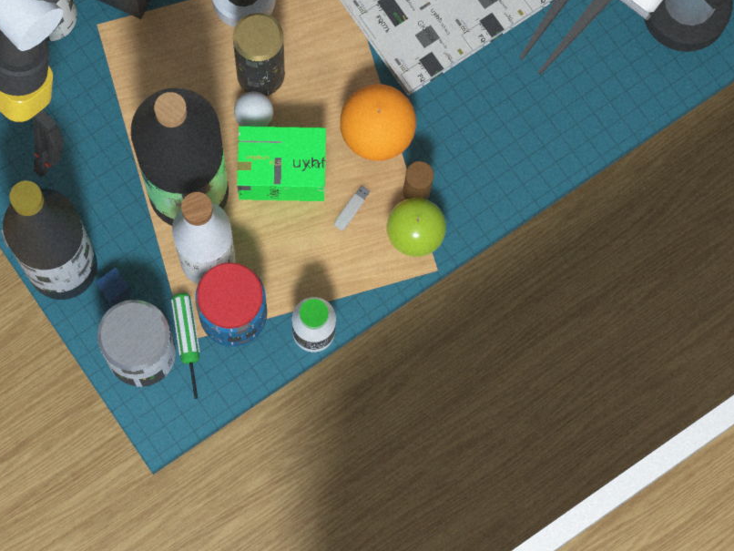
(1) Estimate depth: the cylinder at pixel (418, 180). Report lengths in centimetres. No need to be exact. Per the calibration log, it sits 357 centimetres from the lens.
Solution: 357 centimetres
